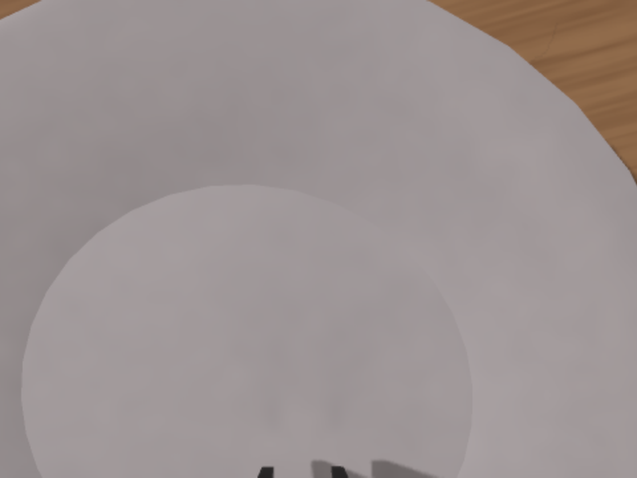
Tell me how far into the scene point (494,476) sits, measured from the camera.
Roughly 4.4 inches.
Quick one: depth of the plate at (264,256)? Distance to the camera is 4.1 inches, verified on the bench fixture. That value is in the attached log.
That's 4.1 inches.
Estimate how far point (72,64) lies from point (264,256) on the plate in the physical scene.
I get 2 inches.
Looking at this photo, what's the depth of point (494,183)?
The camera is 3.7 inches from point (494,183).
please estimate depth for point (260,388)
The camera is 4.3 inches from point (260,388).
